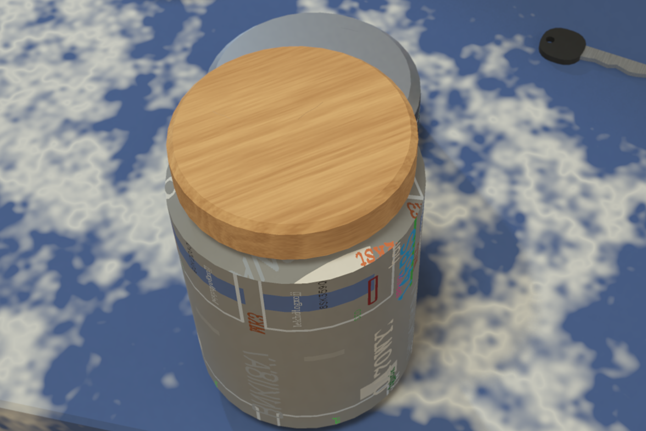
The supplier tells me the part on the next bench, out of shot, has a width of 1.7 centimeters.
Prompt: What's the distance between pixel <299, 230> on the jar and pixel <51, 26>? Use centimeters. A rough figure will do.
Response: 26 centimeters

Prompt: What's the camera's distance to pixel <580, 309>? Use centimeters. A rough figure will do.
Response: 38 centimeters

